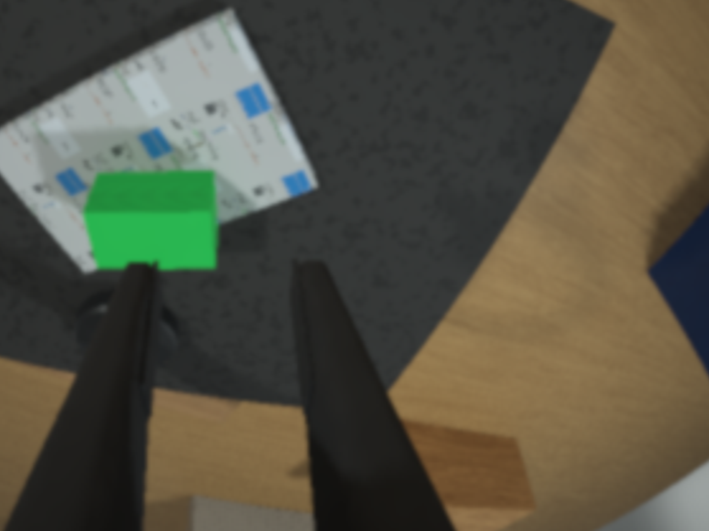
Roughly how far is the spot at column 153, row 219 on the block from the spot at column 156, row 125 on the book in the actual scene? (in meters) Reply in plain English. Close to 0.057 metres.
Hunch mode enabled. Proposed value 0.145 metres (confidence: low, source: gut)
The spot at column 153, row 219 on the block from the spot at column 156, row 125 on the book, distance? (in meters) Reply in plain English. approx 0.057 metres
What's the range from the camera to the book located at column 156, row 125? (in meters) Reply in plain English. Its depth is about 0.295 metres.
